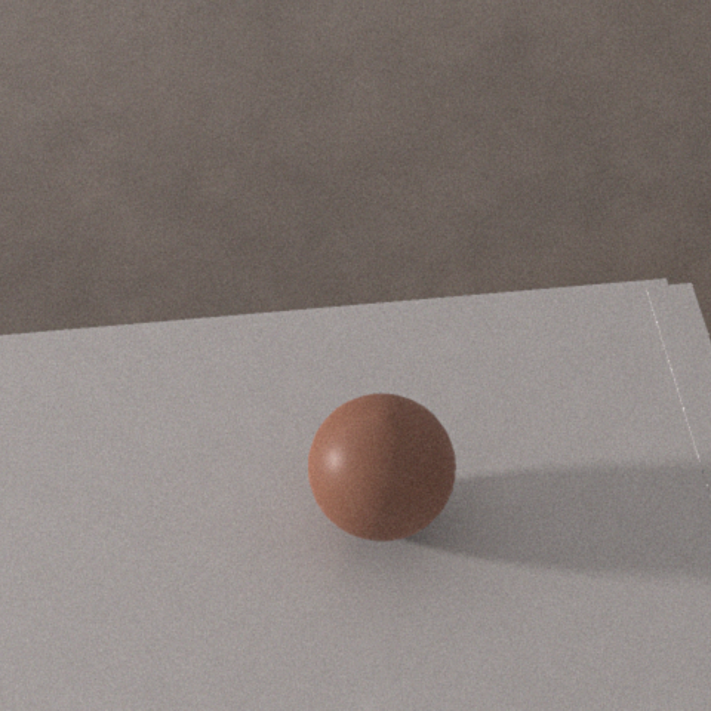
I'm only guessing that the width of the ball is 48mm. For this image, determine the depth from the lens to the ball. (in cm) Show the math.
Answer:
True size ≈ 4.2 cm
Opposite edges: (308, 466), (455, 466)
Size in the image = 455 - 308 = 147 px
Focal length ≈ 2440 px
Depth = focal length · true size / size in the image = 2440 · 4.2 / 147 = 69.7 cm
